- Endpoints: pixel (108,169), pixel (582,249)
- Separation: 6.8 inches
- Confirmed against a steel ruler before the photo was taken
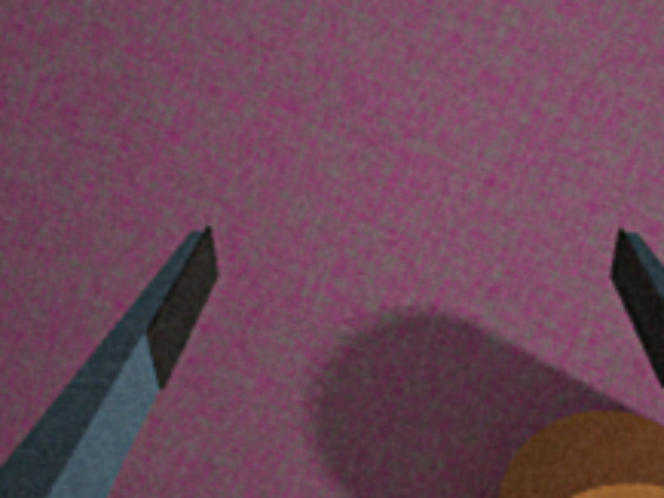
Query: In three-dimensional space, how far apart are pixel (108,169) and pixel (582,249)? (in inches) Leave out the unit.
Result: 6.8
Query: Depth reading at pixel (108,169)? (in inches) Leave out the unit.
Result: 8.8
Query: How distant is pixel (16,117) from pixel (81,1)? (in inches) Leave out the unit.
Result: 2
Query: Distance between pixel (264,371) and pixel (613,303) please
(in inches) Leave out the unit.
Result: 5.1
